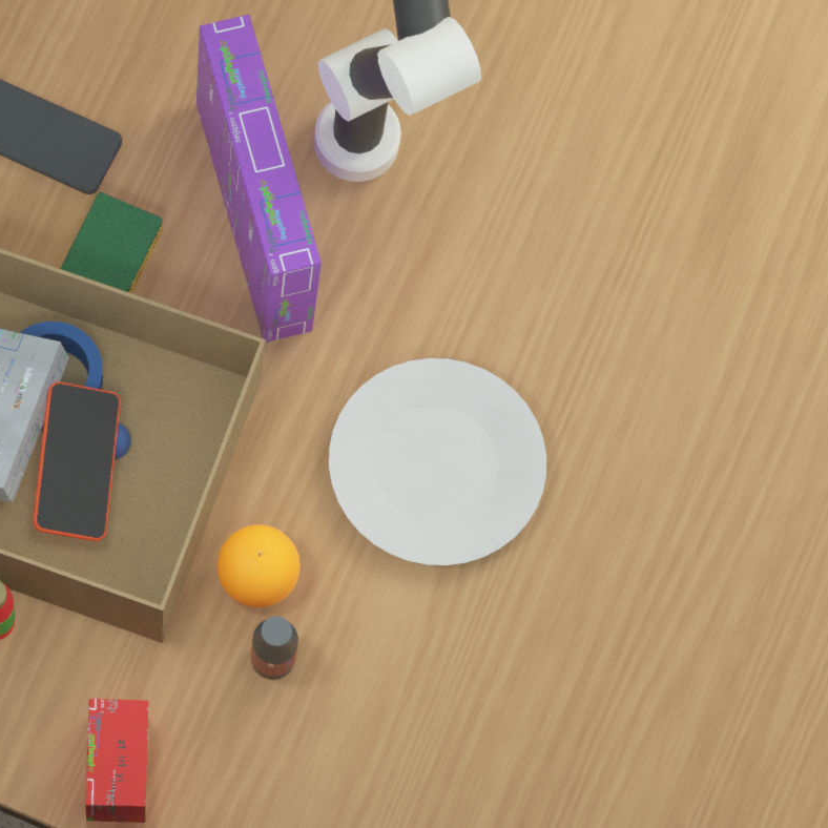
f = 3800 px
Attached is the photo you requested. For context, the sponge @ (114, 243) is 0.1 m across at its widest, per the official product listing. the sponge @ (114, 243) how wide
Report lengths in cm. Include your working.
Actual span = 10.0 cm (your figure)
There's nothing to calculate: the width is 10.0 cm.
